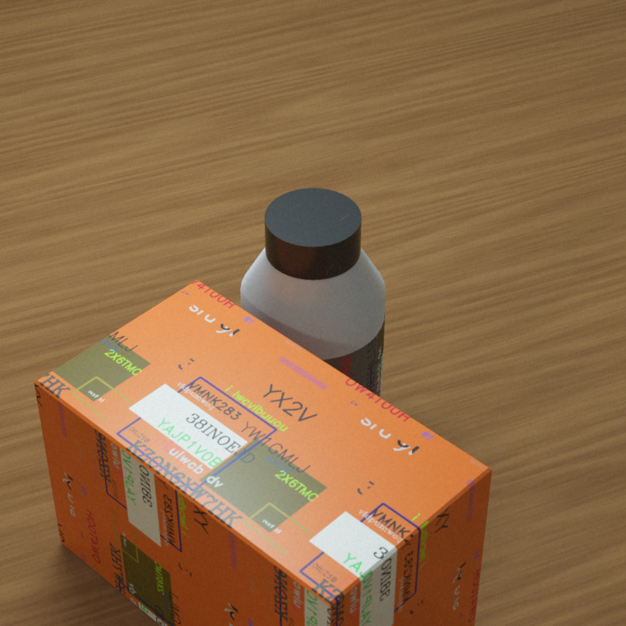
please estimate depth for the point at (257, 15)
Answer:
0.744 meters
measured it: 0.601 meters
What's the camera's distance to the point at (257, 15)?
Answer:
0.601 meters
